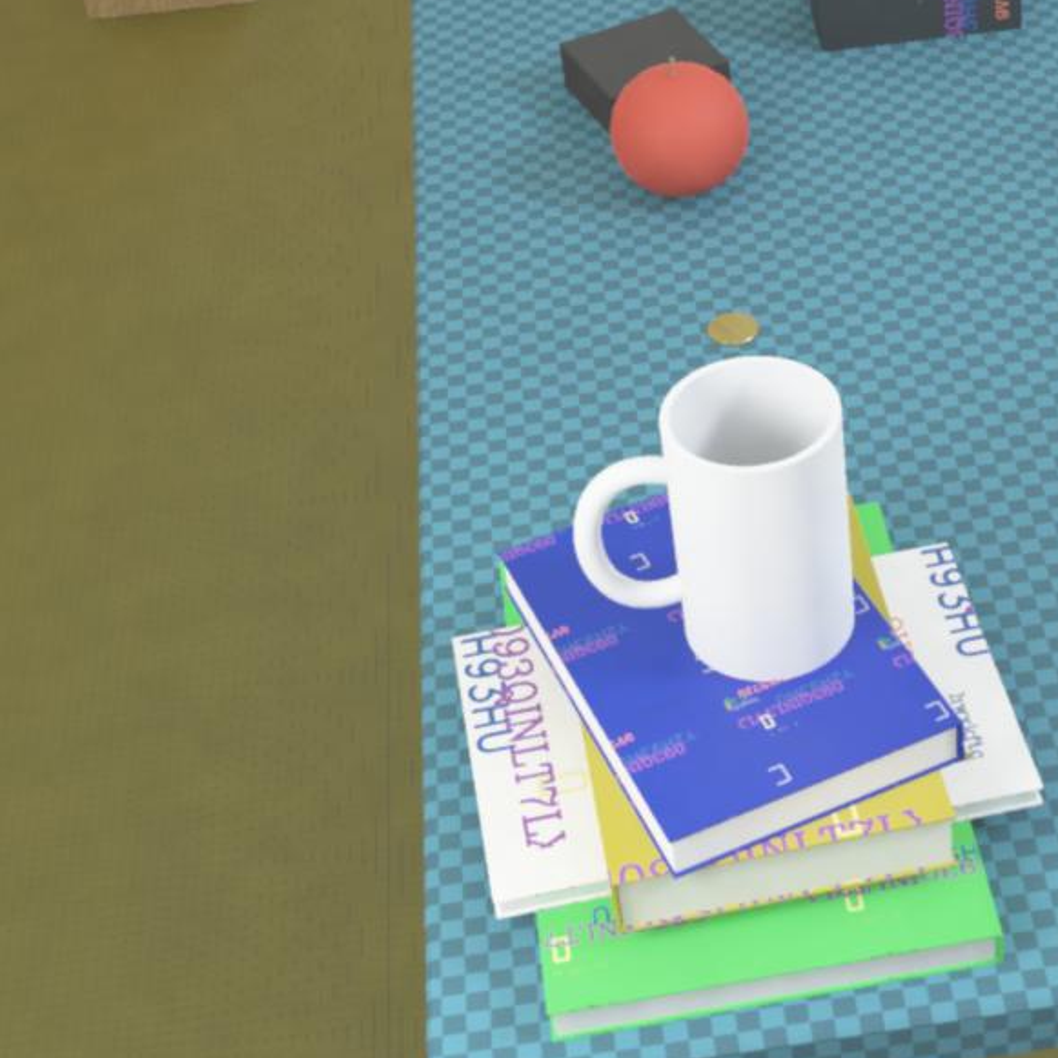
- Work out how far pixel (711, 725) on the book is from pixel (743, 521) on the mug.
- Approx. 0.086 meters.
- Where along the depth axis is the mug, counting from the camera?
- Approx. 0.887 meters.
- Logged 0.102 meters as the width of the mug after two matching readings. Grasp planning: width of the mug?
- 0.102 meters.
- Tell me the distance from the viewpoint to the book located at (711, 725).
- Approx. 0.935 meters.
